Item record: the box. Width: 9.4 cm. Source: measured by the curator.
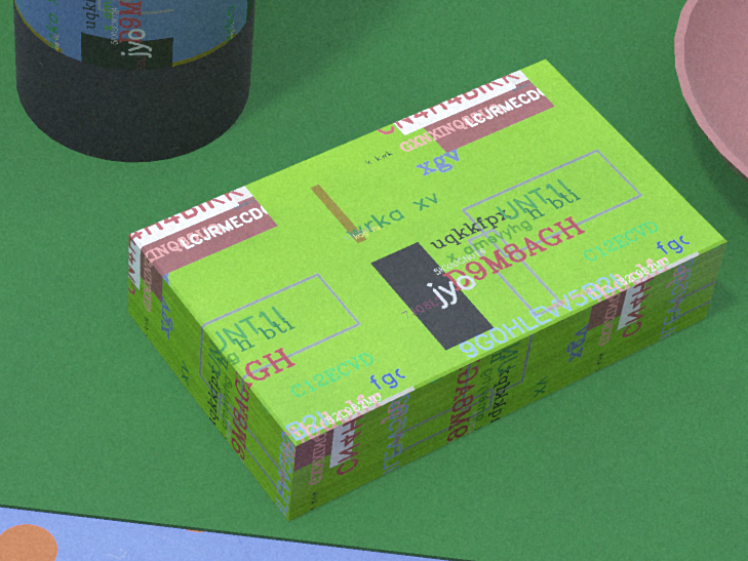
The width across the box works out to 9.4 cm.
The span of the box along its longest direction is 15.3 cm.
